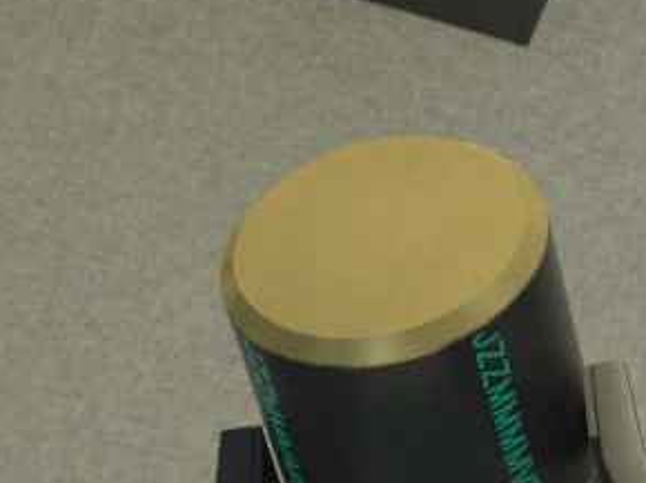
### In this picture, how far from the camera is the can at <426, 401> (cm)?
71.6 cm

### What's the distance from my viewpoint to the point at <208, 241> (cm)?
216.2 cm

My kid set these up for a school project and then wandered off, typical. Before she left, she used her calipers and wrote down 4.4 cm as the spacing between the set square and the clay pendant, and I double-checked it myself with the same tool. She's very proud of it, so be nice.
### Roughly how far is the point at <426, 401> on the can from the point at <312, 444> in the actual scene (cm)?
3.2 cm

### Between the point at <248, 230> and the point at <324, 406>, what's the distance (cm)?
4.7 cm

